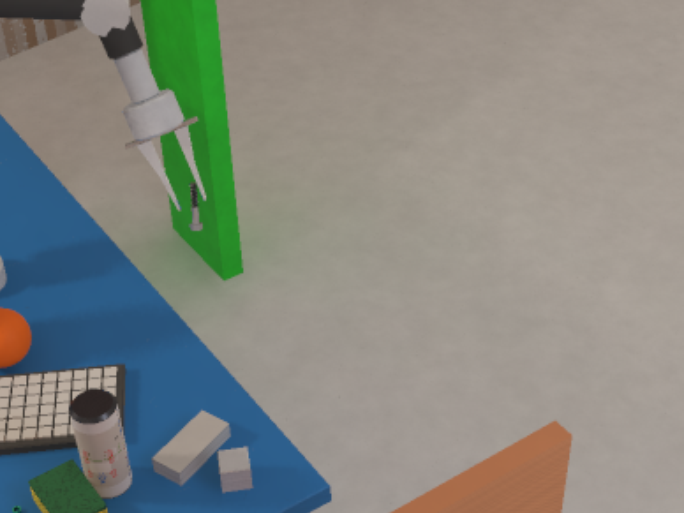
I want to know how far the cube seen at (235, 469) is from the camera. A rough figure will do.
5 ft.
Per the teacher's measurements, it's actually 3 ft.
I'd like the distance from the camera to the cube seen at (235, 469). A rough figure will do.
3 ft.
